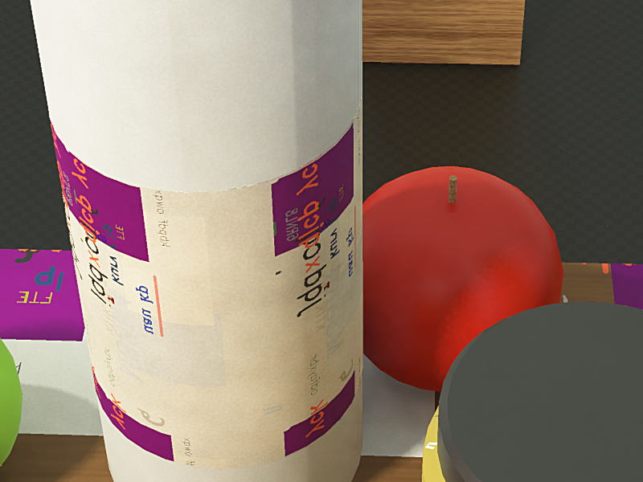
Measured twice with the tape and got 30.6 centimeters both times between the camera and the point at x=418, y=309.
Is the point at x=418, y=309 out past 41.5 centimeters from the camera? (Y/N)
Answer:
N
